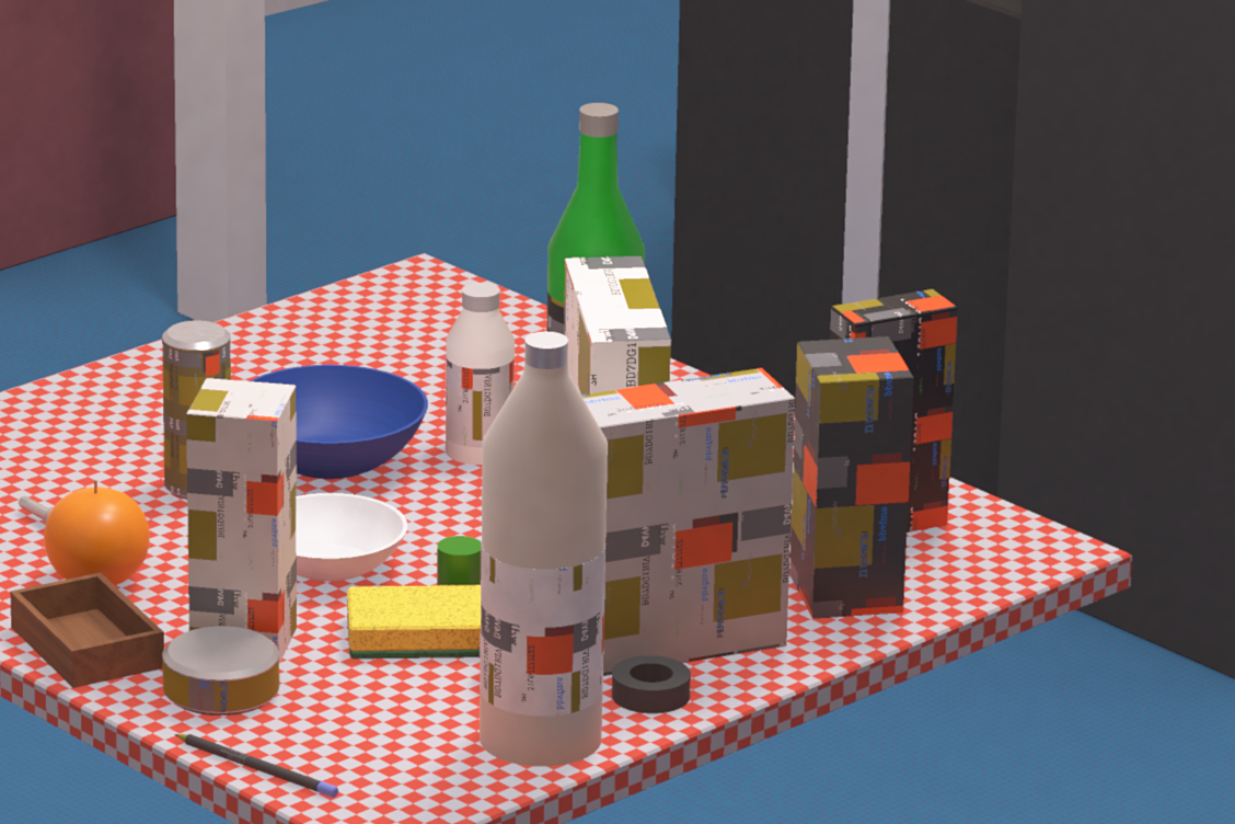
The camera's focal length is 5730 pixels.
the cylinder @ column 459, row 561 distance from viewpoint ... 4.3 m.
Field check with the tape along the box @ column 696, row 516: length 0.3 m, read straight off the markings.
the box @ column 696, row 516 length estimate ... 0.3 m.
